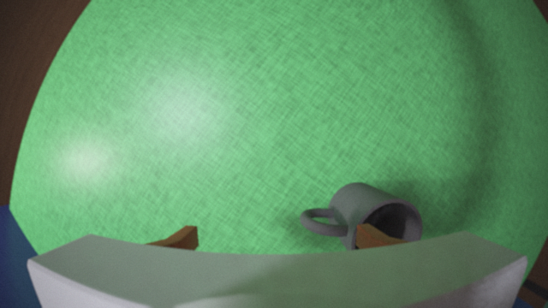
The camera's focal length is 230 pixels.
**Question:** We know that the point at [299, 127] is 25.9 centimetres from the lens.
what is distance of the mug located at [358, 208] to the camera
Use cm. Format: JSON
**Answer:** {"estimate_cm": 18.7}

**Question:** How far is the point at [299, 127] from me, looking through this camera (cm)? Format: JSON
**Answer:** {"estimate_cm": 25.9}

